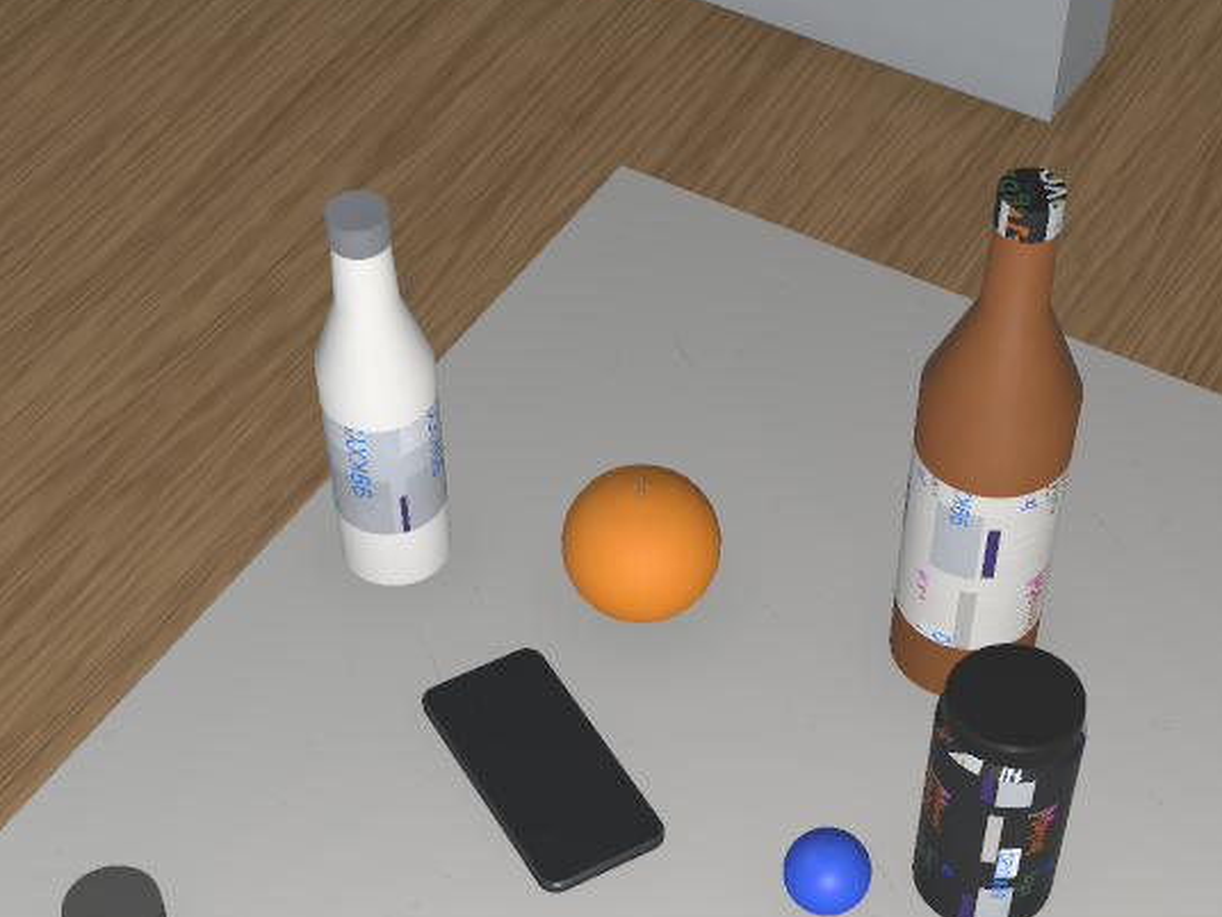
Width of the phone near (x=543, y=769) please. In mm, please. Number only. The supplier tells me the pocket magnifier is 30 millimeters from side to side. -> 69
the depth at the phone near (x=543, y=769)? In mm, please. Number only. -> 1228
